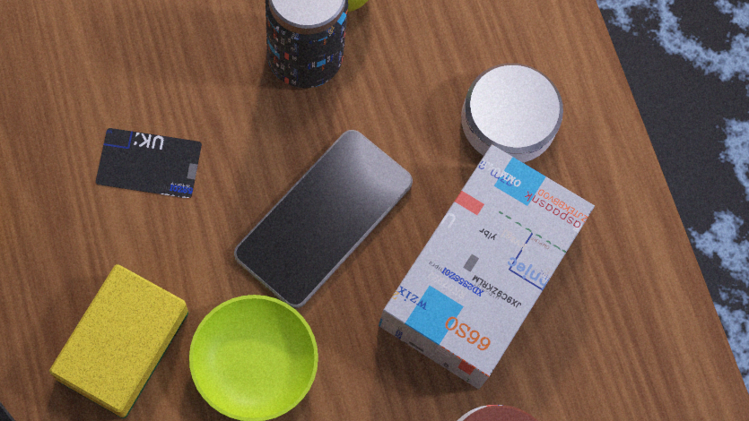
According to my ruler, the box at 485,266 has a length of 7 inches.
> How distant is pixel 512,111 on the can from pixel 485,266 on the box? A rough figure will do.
6 inches
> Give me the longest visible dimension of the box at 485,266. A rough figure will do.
Using the given value, 7 inches.
